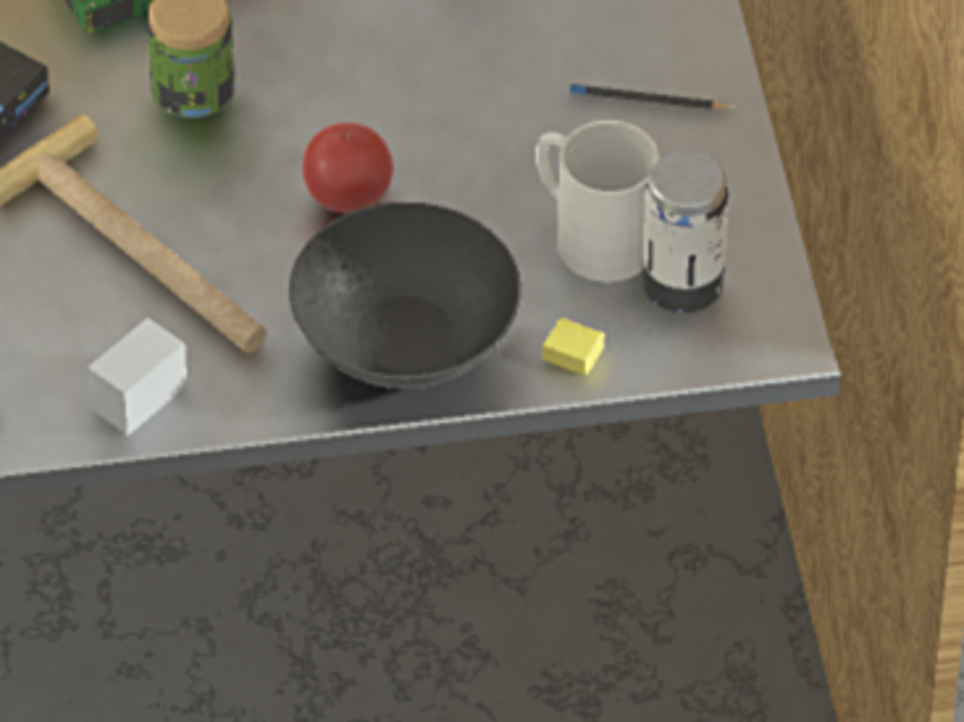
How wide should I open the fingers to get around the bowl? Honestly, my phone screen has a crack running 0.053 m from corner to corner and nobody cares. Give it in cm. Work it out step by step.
Depth ≈ 440.4 cm
Endpoints: (290, 295), (518, 295)
Apparent size = 518 − 290 = 228 px
Focal length ≈ 5400 px
Real size = depth × apparent size ÷ focal length = 440.4 × 228 ÷ 5400 = 18.6 cm
